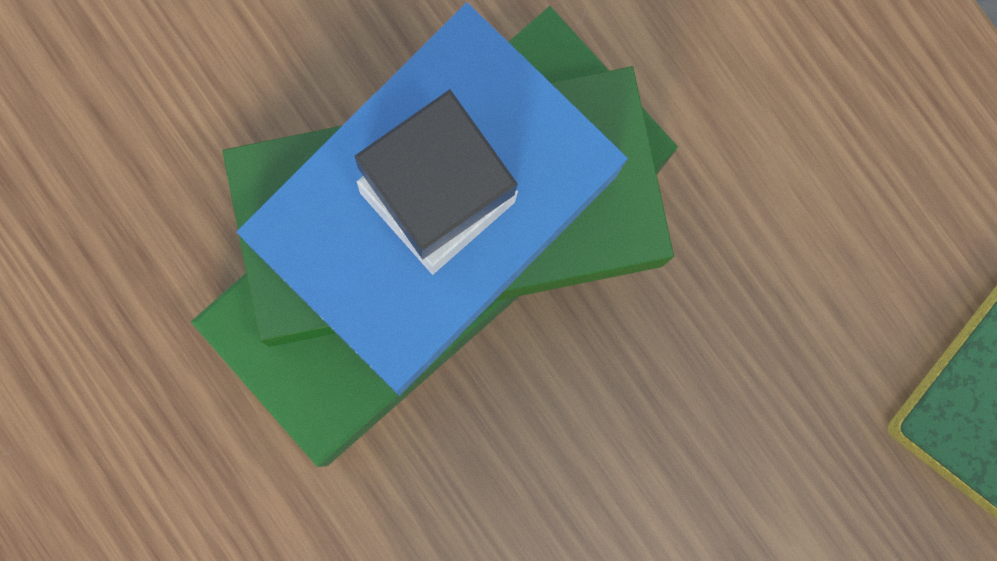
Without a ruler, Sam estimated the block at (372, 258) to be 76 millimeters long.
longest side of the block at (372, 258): 90 millimeters
